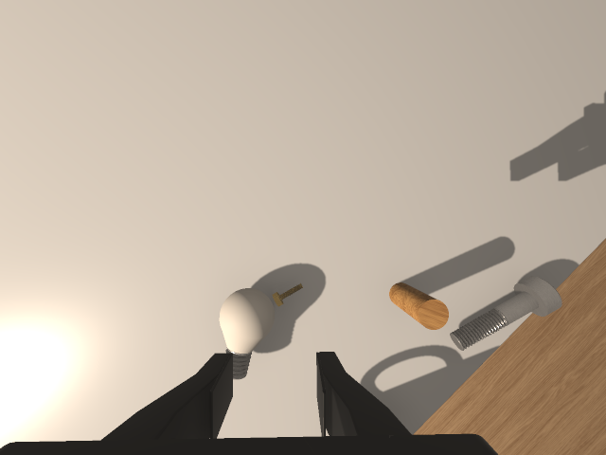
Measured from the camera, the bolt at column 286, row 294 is 12.1 in away.
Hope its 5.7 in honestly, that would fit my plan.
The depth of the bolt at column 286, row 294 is 12.1 in.
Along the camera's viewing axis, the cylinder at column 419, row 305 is 9.7 in out.
